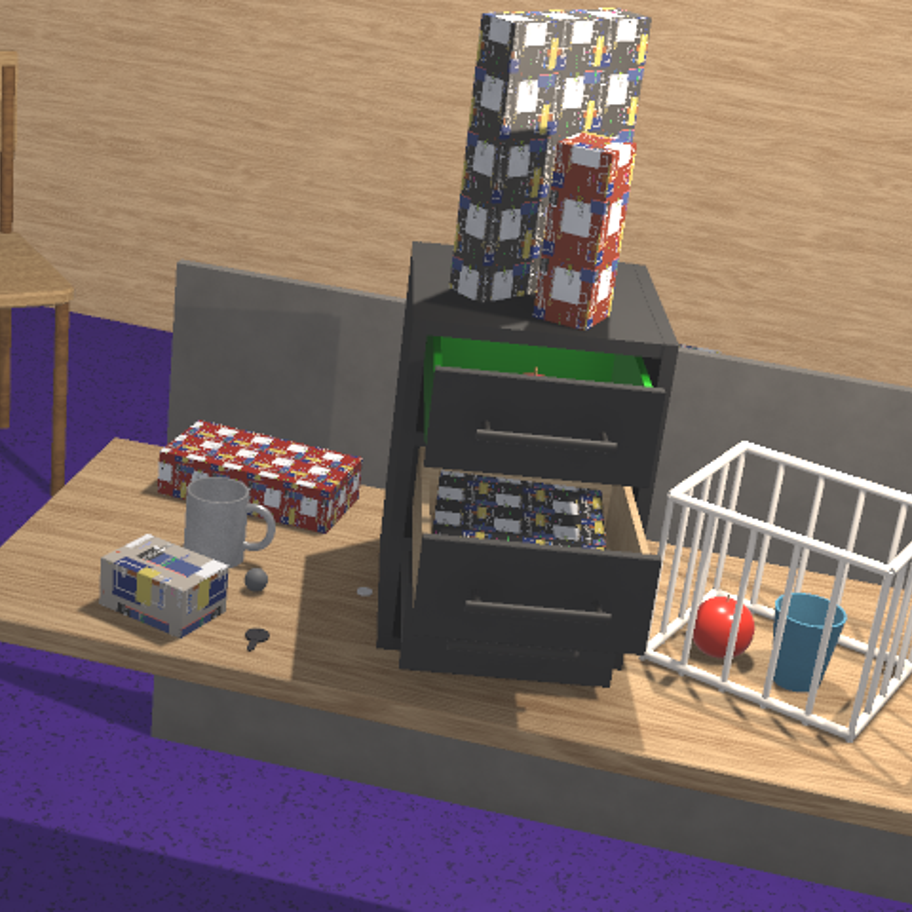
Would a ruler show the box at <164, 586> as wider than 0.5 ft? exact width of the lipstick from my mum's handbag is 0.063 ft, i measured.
no
